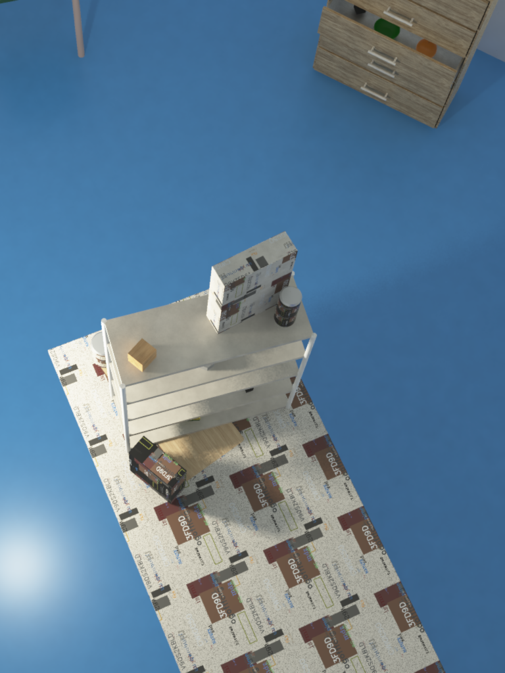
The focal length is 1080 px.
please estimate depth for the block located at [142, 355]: 2.51 m
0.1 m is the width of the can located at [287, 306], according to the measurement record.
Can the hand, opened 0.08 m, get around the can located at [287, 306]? no
